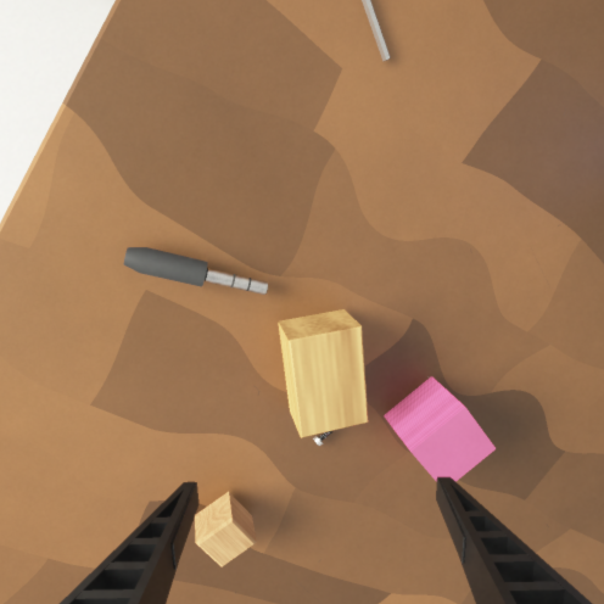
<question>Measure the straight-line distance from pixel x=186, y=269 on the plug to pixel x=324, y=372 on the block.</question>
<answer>7.8 centimeters</answer>
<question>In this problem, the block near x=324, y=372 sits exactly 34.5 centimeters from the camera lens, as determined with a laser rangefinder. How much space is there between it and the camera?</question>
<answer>34.5 centimeters</answer>
